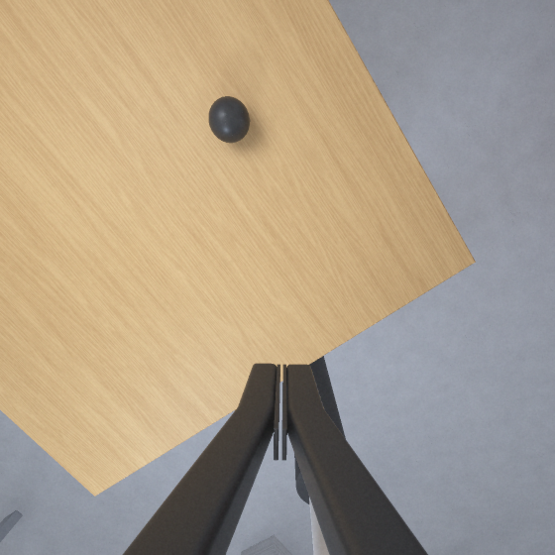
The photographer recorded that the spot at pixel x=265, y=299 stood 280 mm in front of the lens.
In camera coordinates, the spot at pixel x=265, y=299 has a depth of 280 mm.
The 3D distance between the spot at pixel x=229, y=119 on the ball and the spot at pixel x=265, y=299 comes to 156 mm.
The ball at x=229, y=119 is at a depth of 212 mm.
